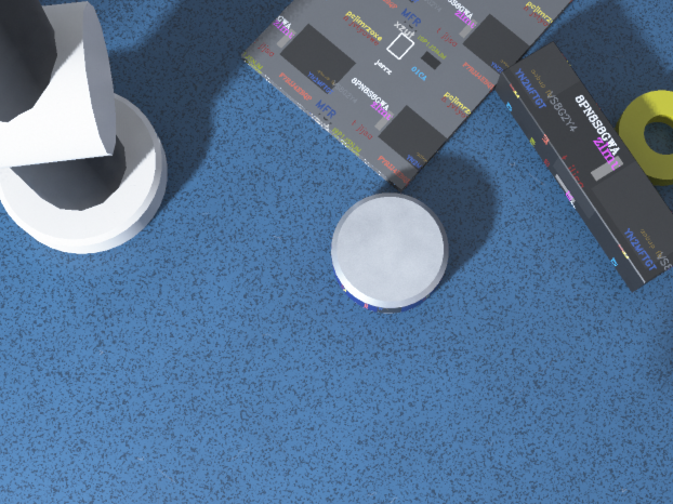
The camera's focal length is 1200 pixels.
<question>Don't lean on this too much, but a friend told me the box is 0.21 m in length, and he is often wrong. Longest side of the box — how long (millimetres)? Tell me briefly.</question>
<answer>It measures roughly 187mm.</answer>
